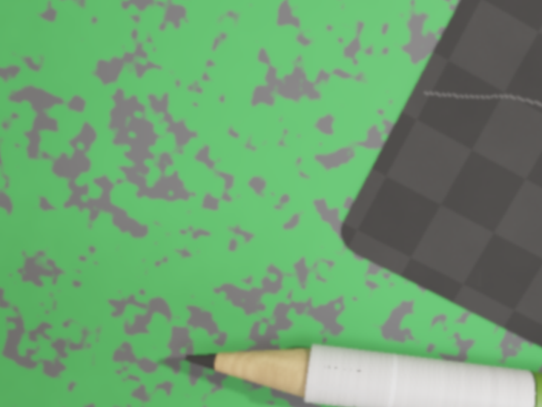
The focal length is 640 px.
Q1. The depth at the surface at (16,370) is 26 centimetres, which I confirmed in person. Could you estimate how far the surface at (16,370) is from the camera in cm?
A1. 26

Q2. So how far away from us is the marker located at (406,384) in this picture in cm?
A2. 21.9

